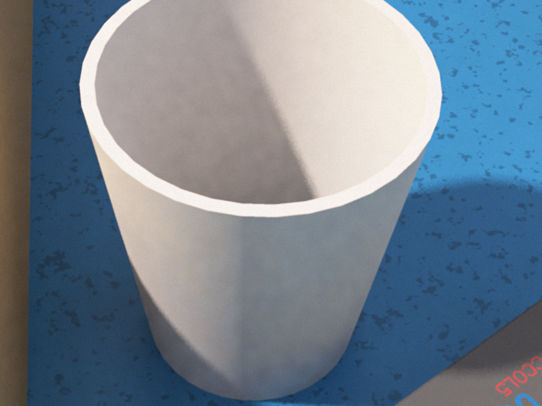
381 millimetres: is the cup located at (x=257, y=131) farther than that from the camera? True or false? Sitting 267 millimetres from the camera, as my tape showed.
False.

